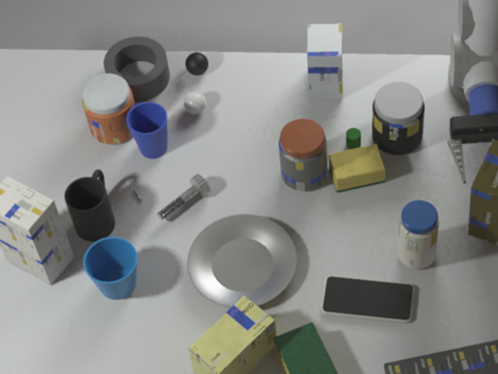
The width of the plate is 0.18 m.
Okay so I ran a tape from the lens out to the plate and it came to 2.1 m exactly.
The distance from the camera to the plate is 2.1 m.
